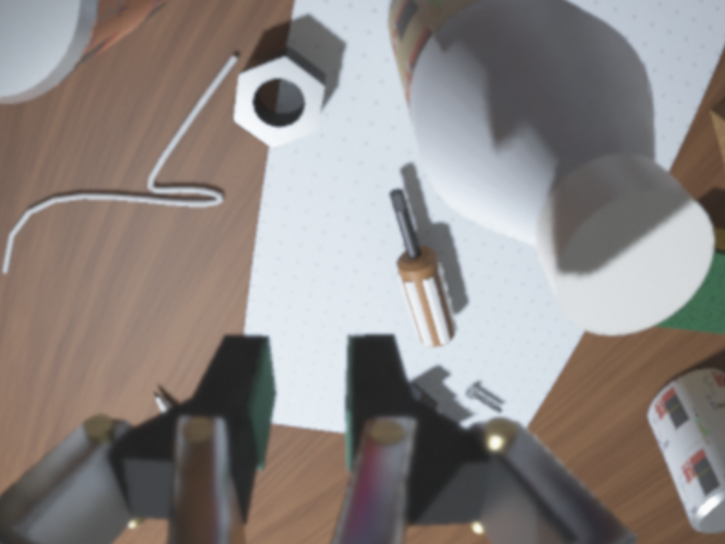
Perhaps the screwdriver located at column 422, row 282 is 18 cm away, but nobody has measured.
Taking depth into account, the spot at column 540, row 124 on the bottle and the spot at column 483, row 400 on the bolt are 32 cm apart.
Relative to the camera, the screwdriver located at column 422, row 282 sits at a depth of 31 cm.
